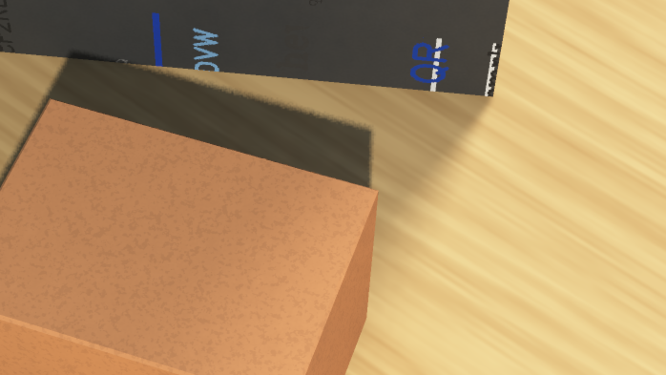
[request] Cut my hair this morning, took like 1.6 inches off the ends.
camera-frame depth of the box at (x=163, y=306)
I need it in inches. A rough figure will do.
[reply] 16 inches
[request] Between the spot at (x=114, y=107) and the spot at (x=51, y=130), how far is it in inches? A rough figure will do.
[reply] 3 inches
